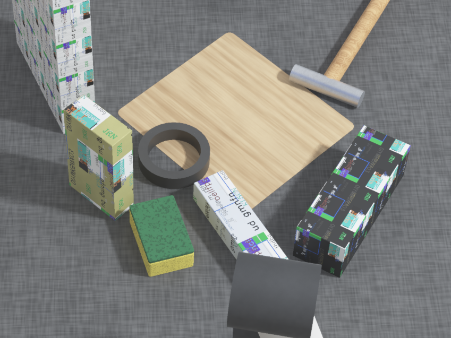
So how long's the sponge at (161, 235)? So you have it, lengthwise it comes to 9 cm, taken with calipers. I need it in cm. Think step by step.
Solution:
Actual span ~ 9.0 cm (given)
Answer: 9.0 cm
